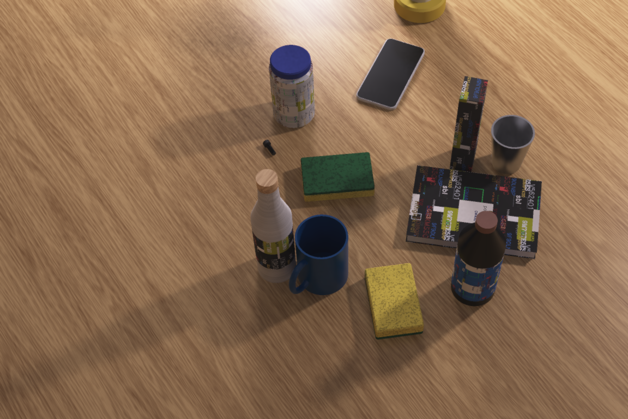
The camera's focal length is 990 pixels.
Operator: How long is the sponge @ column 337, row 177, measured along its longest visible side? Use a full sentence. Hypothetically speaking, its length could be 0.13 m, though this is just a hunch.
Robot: The overall length of the sponge @ column 337, row 177 works out to 0.11 m.
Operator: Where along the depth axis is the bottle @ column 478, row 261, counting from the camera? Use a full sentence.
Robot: The camera is separated from the bottle @ column 478, row 261 by 1.4 m.
